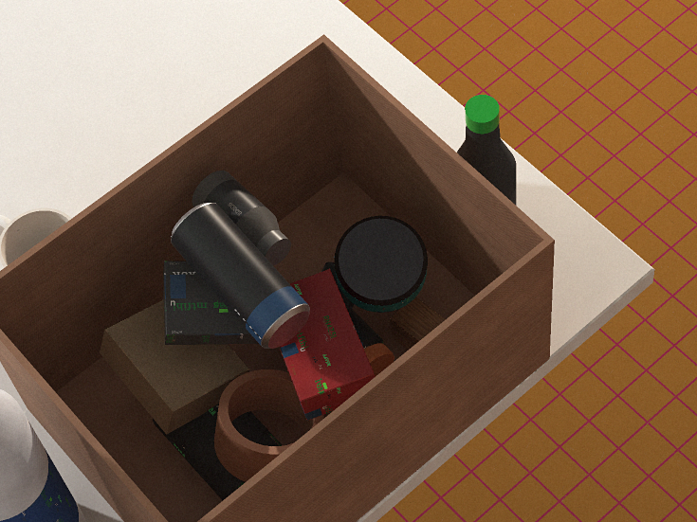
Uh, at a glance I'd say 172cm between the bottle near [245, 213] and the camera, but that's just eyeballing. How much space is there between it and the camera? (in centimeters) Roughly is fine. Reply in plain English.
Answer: About 150cm from the camera.
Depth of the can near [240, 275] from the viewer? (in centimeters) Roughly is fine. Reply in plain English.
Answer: That's 144cm.
